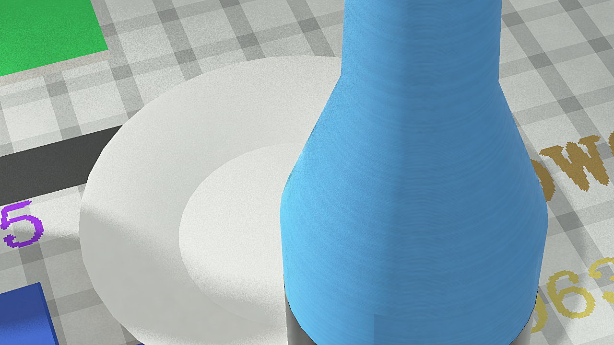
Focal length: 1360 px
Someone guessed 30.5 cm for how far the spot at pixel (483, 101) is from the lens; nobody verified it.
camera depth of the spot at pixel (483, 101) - 26.5 cm.
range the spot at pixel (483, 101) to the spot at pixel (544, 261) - 21.4 cm.
